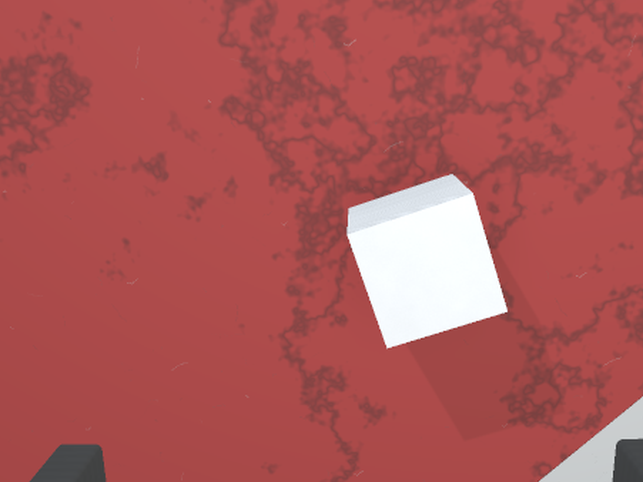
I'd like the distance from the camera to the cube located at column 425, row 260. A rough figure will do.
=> About 28 cm
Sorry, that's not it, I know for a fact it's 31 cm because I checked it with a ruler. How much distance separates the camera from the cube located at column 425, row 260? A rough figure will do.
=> 31 cm
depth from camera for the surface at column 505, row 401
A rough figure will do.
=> About 40 cm
